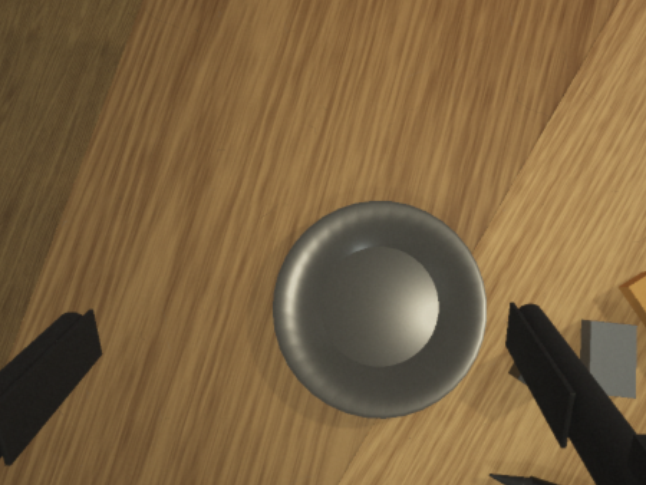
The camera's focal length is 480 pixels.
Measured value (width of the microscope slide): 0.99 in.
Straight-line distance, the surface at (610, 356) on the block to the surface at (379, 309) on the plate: 7.2 in.
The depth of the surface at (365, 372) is 15.6 in.
